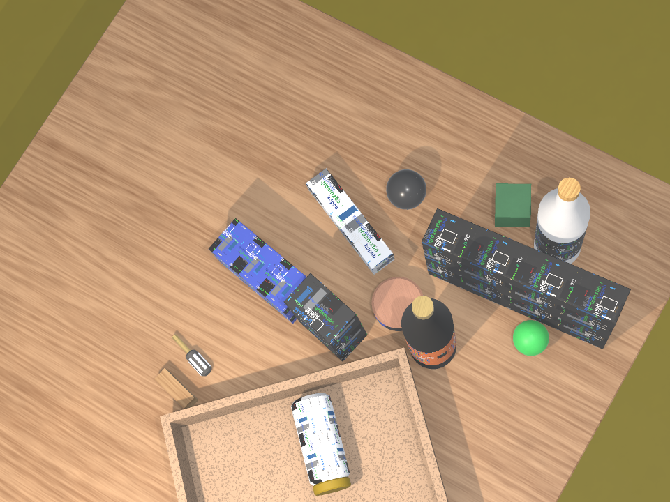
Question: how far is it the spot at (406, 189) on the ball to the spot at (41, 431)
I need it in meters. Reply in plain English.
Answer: Estimated: 0.73 m.

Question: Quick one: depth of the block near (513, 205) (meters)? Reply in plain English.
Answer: That's 1.86 m.

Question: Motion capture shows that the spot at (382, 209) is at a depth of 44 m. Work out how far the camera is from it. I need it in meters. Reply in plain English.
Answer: I think there's been a mix-up: it looks like 1.95 m, not 44 m.

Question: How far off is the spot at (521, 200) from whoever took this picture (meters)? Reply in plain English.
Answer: 1.86 m or so.

